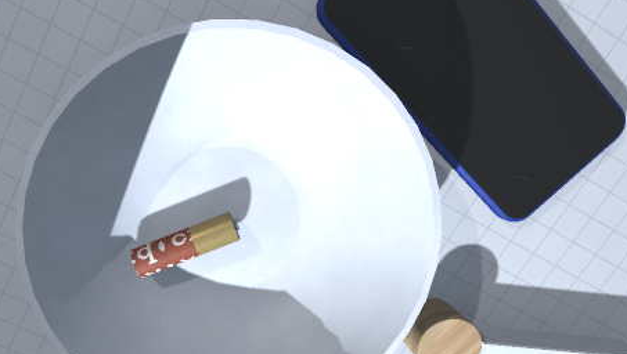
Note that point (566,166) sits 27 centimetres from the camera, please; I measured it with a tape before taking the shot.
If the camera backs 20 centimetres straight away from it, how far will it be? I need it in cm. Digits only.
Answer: 47
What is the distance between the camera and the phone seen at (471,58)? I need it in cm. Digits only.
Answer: 25.2
